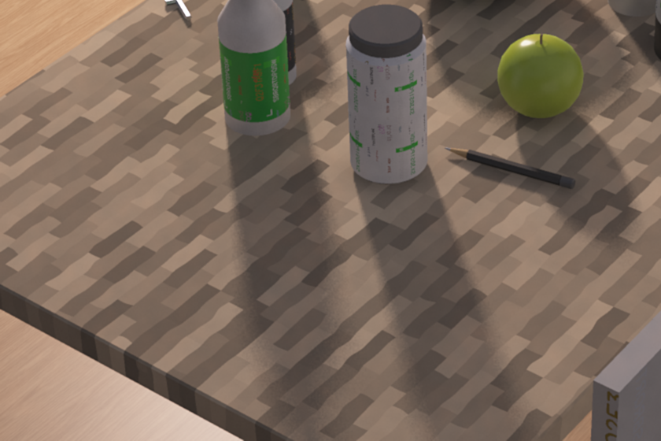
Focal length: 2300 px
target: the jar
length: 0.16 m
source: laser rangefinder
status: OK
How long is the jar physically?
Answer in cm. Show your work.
True size ≈ 16.0 cm (as stated)
No estimate is needed, so the answer is 16.0 cm.
